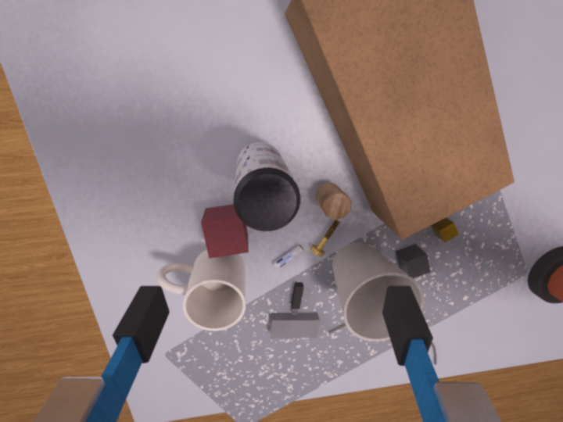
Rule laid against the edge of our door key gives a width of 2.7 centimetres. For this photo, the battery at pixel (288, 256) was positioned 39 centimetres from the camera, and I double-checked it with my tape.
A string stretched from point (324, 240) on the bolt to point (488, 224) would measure 22.7 centimetres.
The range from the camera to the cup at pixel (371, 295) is 39.7 centimetres.
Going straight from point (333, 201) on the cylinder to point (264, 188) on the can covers 12.7 centimetres.
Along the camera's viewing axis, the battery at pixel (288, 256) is 39 centimetres out.
